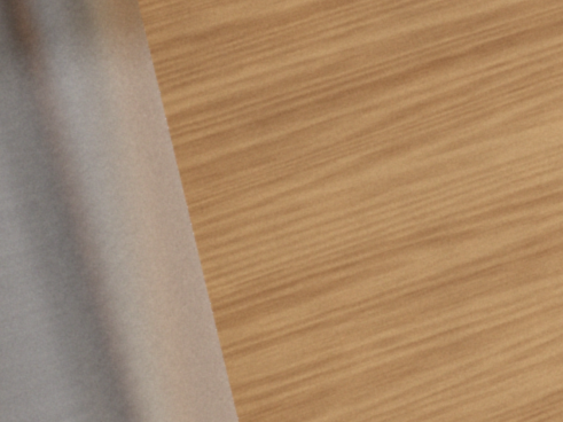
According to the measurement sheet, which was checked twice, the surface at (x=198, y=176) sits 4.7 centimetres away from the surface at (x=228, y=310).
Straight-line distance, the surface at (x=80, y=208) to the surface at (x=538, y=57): 36.2 centimetres.
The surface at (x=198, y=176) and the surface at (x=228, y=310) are 4.7 centimetres apart.
